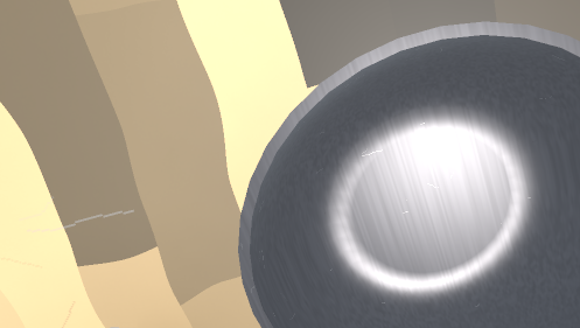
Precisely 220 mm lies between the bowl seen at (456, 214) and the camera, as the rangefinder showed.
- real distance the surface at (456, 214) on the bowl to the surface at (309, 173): 58 mm
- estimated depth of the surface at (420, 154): 210 mm
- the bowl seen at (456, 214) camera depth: 220 mm
